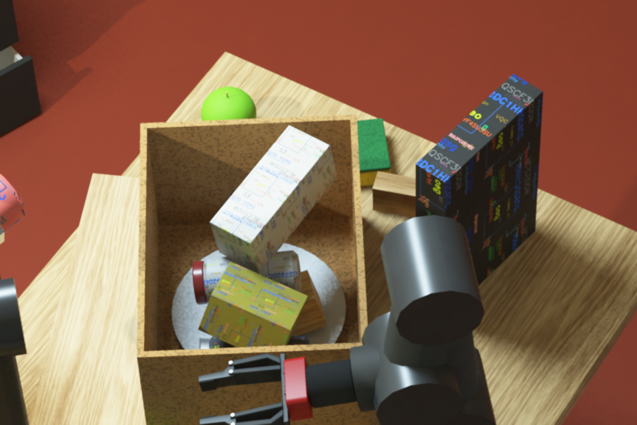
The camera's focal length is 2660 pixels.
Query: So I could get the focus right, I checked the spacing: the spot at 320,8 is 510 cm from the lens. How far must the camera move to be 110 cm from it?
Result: 400 cm
